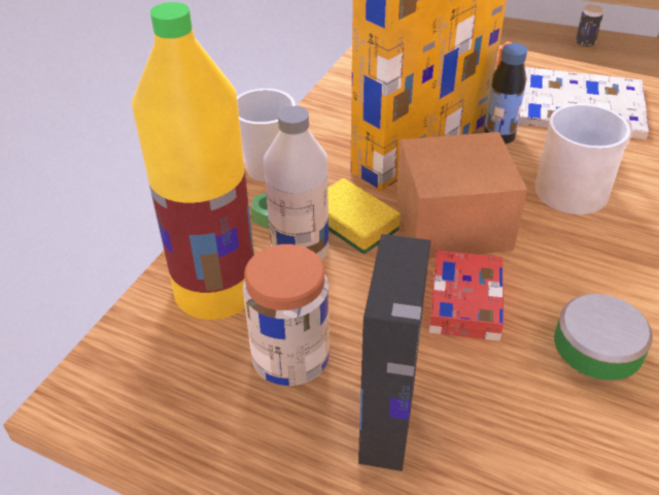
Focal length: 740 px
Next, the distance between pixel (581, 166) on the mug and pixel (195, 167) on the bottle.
~44 cm
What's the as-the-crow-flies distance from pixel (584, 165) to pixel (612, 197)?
~9.5 cm
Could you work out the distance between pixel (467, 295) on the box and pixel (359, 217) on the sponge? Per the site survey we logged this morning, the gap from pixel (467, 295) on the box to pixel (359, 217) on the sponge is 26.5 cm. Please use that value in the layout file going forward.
26.5 cm
